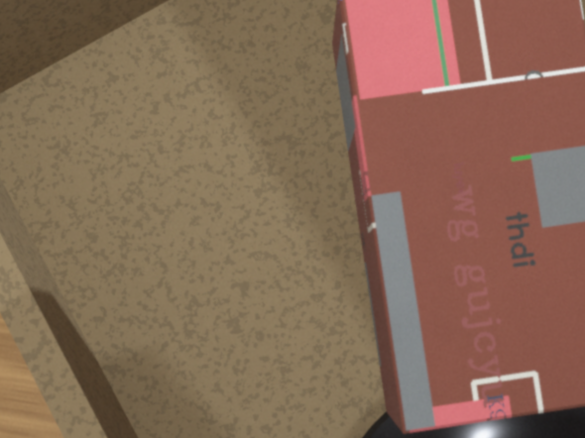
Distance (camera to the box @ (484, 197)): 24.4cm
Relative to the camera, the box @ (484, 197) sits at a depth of 24.4cm.
